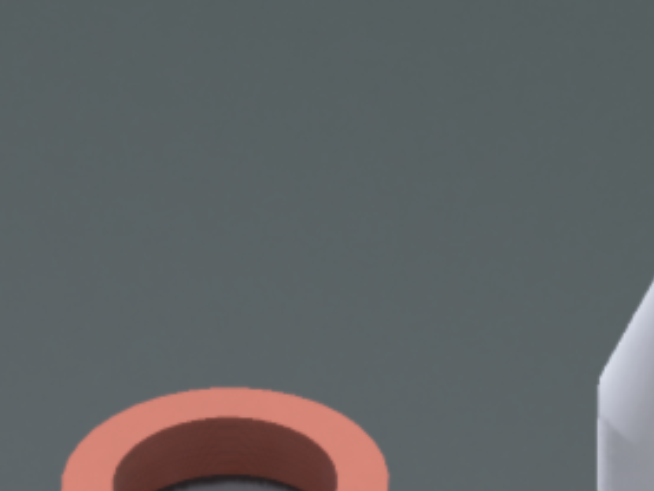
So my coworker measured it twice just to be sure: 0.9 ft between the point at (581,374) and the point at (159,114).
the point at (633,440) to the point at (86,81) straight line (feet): 2.2
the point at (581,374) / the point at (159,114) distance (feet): 0.9
